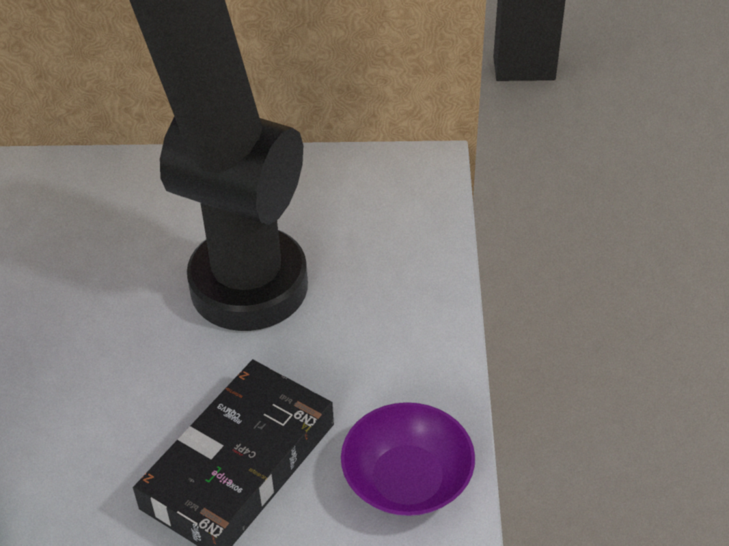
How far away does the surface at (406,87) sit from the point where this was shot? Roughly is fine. Around 125 centimeters
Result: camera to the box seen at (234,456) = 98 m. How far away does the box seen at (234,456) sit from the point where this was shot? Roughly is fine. 98 m can't be right. It looks like about 98 centimeters.
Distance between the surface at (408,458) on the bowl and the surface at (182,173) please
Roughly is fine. Around 31 centimeters
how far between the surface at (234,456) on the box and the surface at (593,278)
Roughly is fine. Around 119 centimeters
